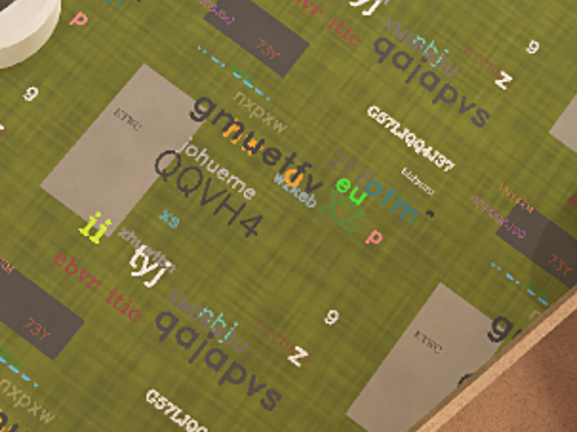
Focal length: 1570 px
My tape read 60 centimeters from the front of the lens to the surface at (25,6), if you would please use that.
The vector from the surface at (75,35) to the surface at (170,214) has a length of 8 centimeters.
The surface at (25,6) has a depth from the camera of 60 centimeters.
